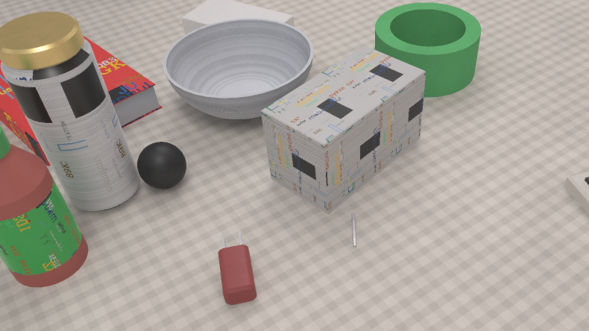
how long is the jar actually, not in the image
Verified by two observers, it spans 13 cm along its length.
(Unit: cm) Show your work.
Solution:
Real span = 13.0 cm (given)
So the length is 13.0 cm.
